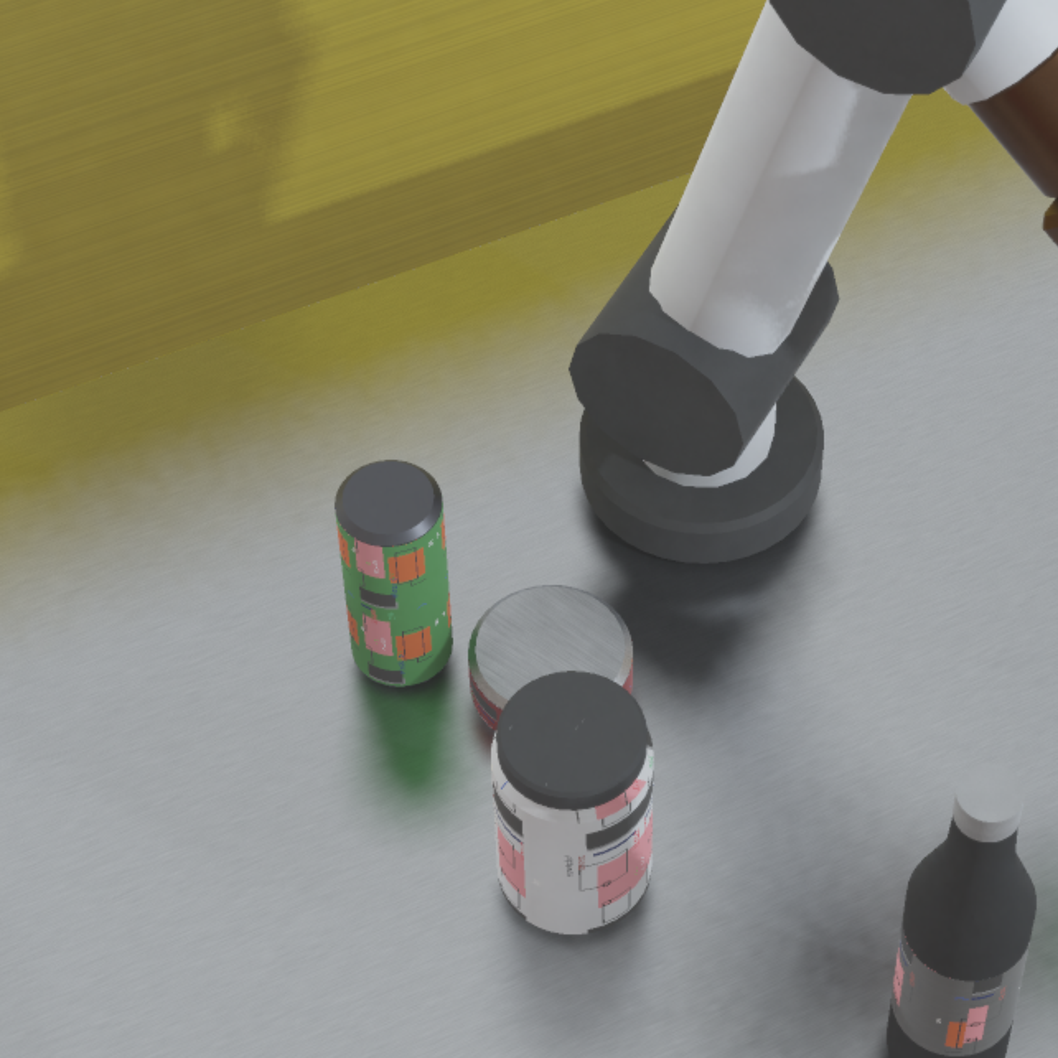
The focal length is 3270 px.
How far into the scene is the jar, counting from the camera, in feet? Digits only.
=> 5
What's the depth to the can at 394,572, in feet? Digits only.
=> 5.3
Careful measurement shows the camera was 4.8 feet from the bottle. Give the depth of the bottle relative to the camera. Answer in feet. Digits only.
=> 4.8
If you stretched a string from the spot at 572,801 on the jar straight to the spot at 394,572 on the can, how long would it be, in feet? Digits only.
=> 0.6
